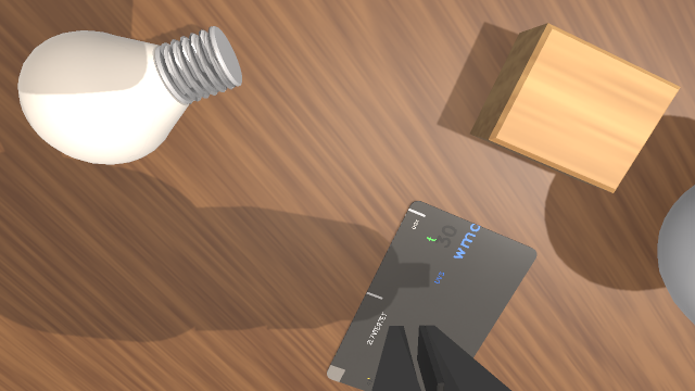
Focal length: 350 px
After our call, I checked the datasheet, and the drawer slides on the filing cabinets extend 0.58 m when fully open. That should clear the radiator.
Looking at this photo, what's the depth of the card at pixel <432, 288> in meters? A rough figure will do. 0.14 m
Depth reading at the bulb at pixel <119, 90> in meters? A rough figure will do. 0.09 m
